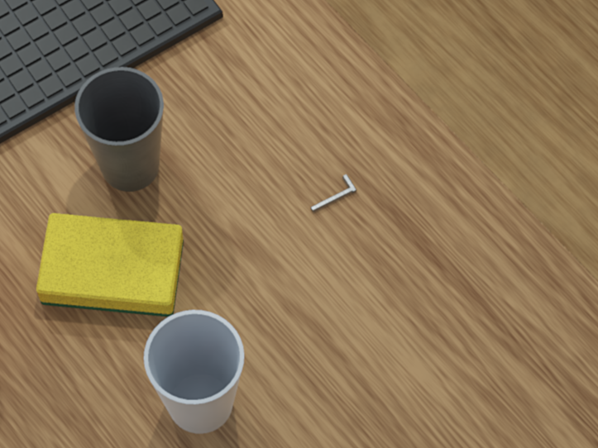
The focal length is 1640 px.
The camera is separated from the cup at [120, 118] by 1.41 m.
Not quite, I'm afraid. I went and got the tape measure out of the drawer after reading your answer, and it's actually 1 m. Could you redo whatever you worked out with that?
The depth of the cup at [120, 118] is 1 m.
